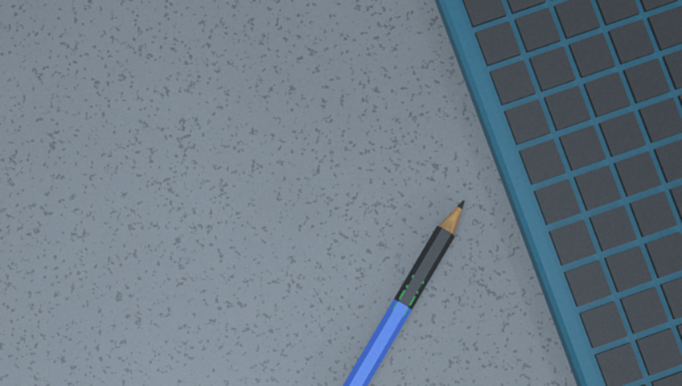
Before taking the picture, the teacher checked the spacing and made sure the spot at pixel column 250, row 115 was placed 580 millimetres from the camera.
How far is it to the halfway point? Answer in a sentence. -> It works out to 290 millimetres.
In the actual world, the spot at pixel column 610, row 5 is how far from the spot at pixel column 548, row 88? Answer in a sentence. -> I get 58 millimetres.
